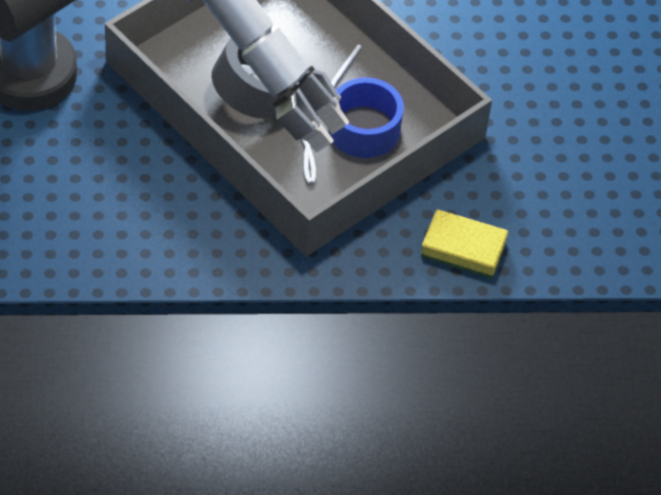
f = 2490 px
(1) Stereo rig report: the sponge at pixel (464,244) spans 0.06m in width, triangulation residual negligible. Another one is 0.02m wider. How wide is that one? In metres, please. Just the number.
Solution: 0.08
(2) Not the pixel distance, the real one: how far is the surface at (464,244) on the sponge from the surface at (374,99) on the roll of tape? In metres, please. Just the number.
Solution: 0.23
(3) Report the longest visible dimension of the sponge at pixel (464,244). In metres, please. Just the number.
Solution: 0.08
